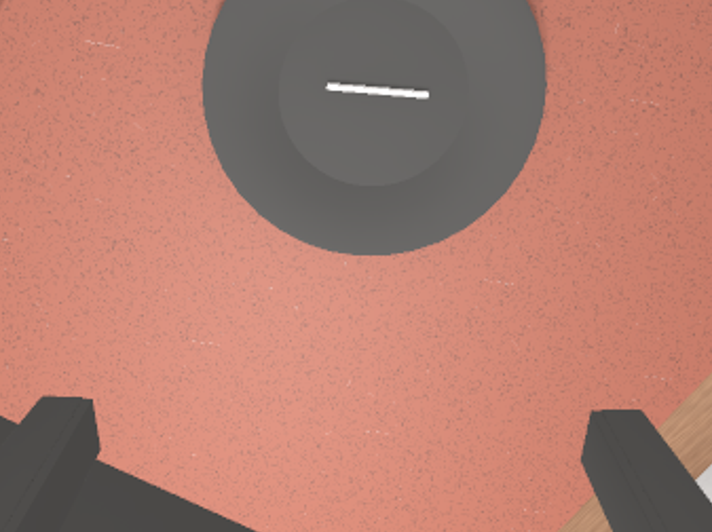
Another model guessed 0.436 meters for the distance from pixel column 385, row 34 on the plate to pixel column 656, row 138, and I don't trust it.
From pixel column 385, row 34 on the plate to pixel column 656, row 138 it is 0.198 meters.
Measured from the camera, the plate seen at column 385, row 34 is 0.365 meters away.
